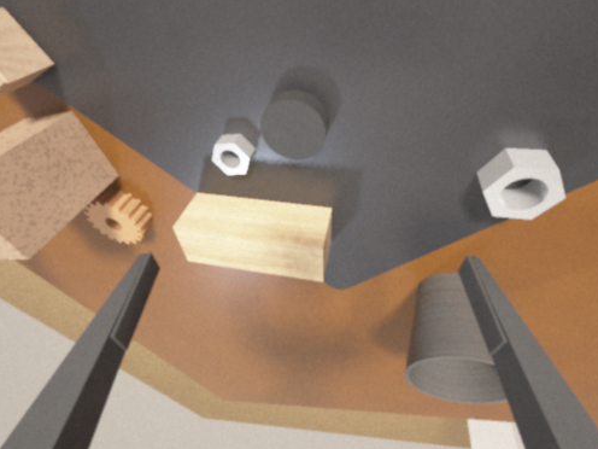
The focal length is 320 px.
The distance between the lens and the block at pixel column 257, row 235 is 0.24 m.
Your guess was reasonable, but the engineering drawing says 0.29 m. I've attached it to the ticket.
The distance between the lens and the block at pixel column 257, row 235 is 0.29 m.
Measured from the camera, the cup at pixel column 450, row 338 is 0.28 m away.
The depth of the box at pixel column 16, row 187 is 0.26 m.
